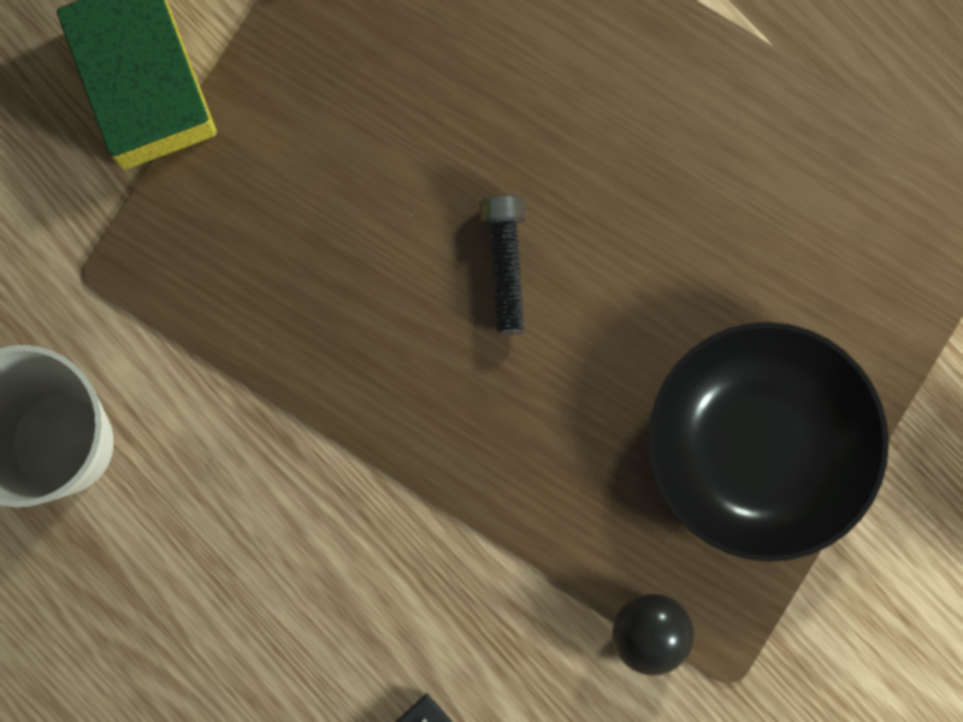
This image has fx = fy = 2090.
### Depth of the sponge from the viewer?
approx. 111.1 cm

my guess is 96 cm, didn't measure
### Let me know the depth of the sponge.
approx. 111.1 cm

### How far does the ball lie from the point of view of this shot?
approx. 106.7 cm

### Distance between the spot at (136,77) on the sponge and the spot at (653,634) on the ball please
approx. 40.1 cm

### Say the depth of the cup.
approx. 112.5 cm

